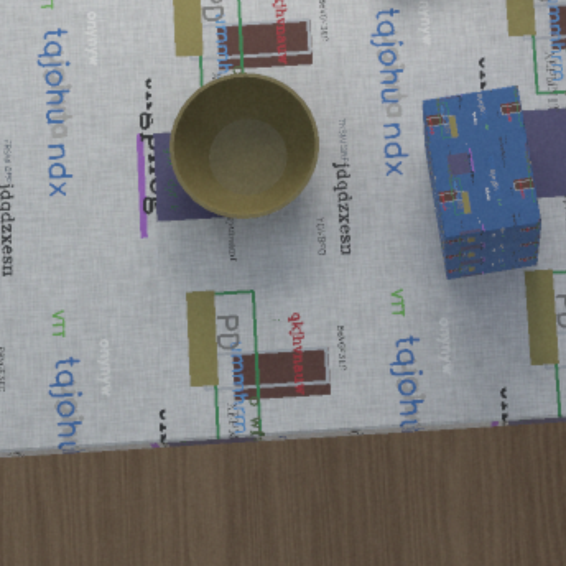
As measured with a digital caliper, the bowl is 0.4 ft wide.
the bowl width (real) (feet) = 0.4
